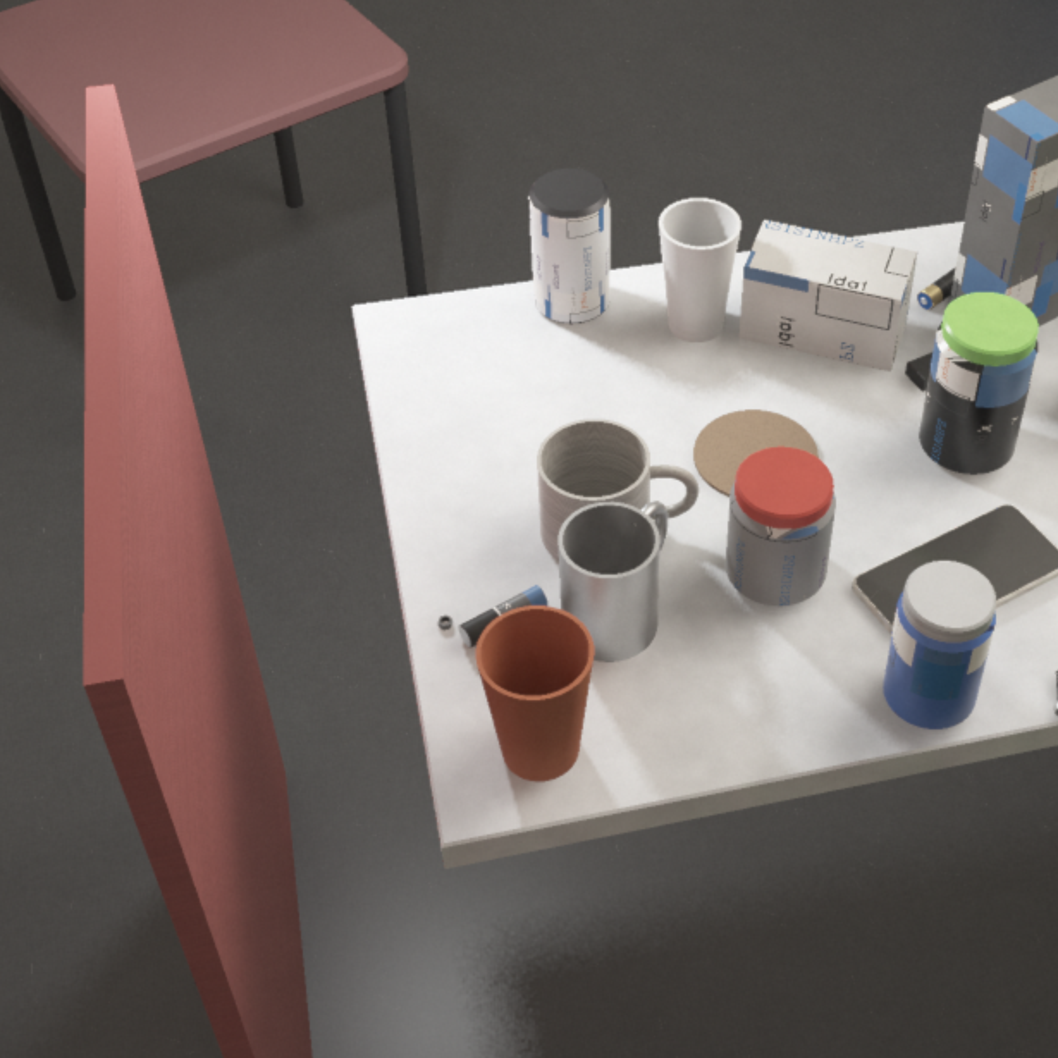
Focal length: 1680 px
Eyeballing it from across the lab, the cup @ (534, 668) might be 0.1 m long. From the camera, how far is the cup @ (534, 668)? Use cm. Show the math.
Physical size ≈ 11.7 cm
Edge pixels: (535, 606), (535, 780)
Apparent size = 780 - 606 = 174 px
Depth = focal length * physical size / apparent size = 1680 * 11.7 / 174 = 113.0 cm
